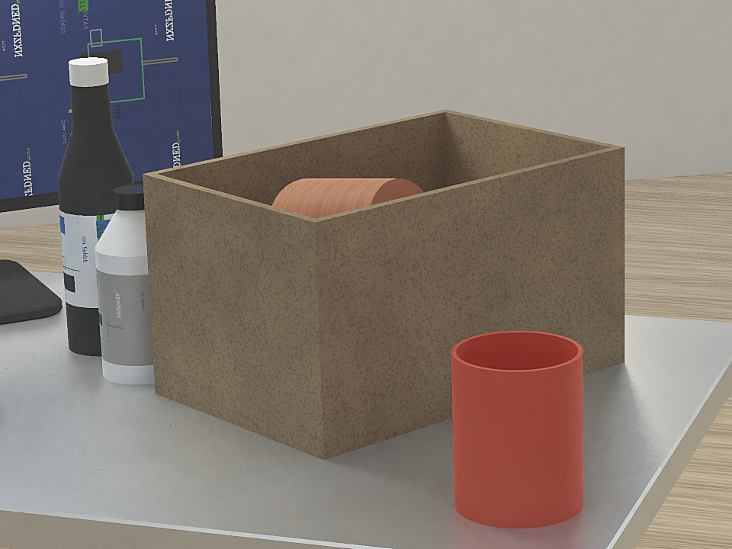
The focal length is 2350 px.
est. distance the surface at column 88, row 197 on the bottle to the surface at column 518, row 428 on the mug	0.49m.
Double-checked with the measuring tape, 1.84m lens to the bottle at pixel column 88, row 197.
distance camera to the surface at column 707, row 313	4.01m.
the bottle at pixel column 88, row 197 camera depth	1.84m.
